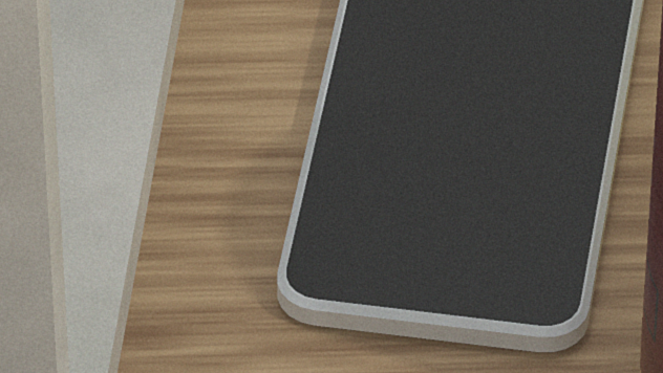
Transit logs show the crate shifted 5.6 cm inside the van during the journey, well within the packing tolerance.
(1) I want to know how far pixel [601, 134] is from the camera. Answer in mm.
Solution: The camera is separated from pixel [601, 134] by 1205mm.
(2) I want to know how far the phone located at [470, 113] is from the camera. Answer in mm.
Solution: The distance from the camera to the phone located at [470, 113] is 1210mm.
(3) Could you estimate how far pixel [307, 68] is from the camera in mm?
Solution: Pixel [307, 68] has a depth from the camera of 1232mm.
